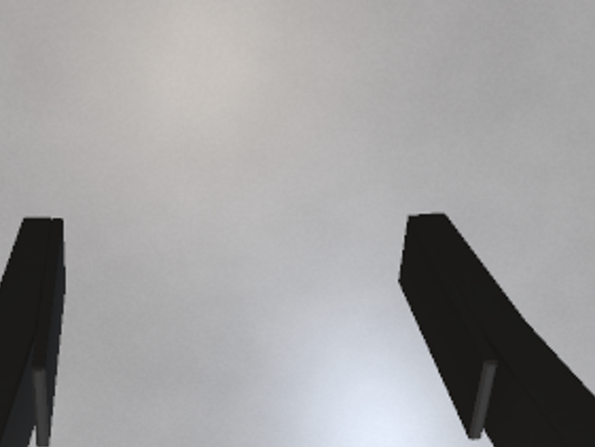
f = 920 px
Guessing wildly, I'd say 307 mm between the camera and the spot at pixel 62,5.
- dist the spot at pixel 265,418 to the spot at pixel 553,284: 75 mm
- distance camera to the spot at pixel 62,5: 175 mm
